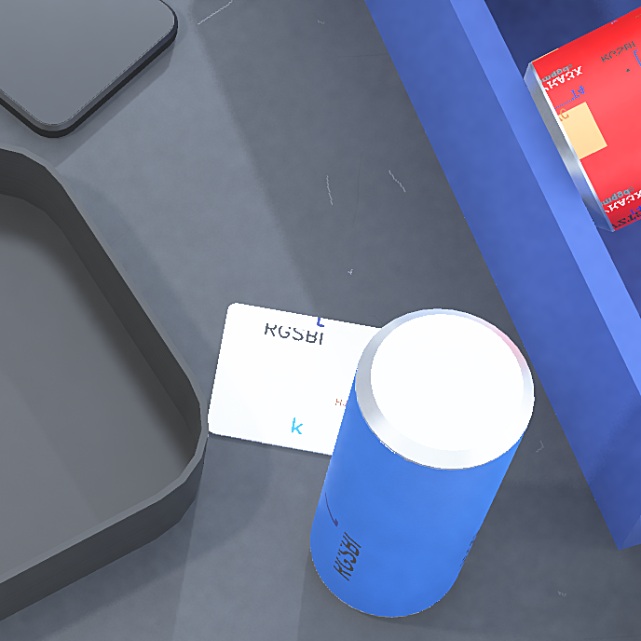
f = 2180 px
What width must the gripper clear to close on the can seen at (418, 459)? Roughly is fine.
approximately 5 centimetres
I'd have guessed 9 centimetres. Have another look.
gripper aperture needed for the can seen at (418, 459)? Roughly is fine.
approximately 5 centimetres
